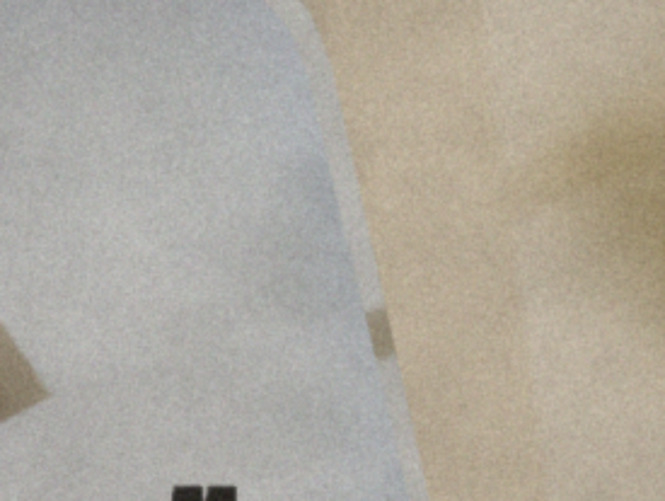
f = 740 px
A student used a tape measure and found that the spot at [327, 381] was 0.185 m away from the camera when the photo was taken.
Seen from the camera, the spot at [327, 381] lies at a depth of 0.185 m.
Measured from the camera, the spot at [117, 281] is 0.168 m away.
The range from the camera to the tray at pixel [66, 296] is 0.169 m.
